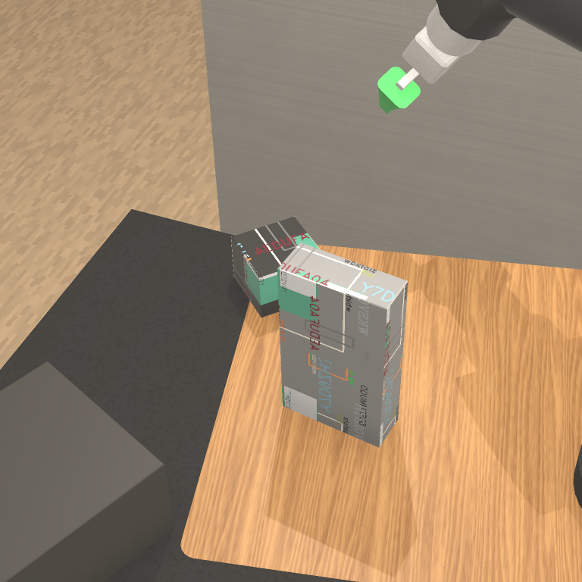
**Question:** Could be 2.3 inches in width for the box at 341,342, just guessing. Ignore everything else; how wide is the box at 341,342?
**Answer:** 4.1 inches

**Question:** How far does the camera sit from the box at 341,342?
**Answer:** 33.9 inches

